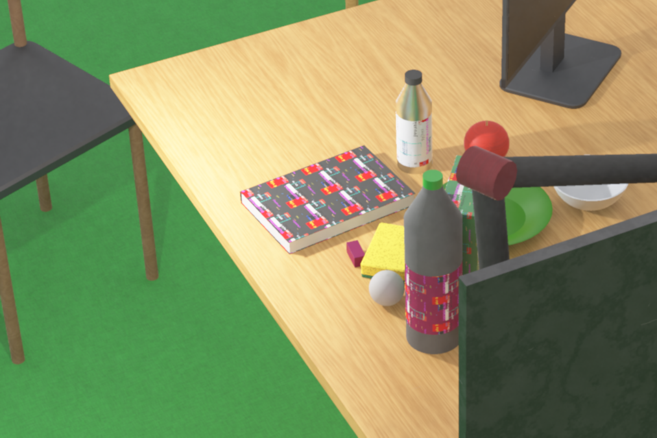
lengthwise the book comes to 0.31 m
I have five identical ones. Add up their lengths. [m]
1.55 m
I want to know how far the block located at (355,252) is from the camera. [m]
roughly 4.08 m
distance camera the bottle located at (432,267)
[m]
roughly 3.75 m
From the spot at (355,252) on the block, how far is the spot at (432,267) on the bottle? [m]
roughly 0.37 m
